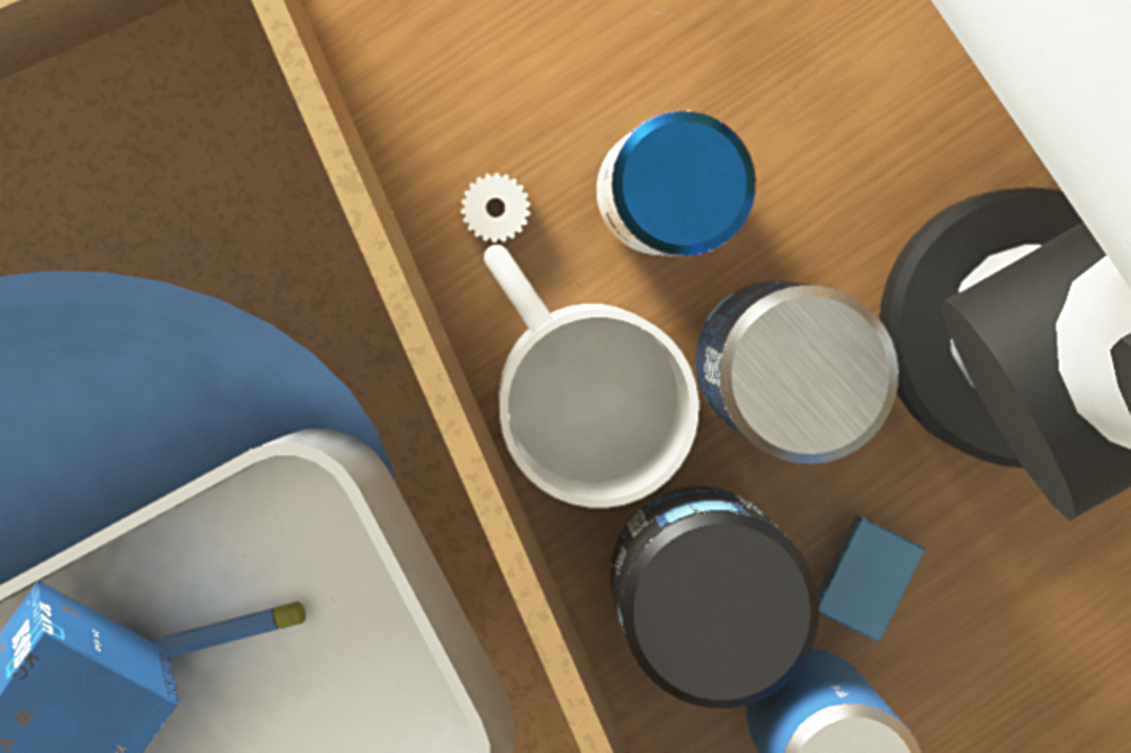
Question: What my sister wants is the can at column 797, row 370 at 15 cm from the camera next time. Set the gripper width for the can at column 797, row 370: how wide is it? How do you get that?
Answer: Distance: about 93.9 cm
Endpoints: (785, 459), (807, 284)
Span in the image = sqrt((807 - 785)^2 + (459 - 284)^2) = 176 px
Focal length: about 2550 px
True span = distance * span in the image / focal length = 93.9 * 176 / 2550 = 6.5 cm
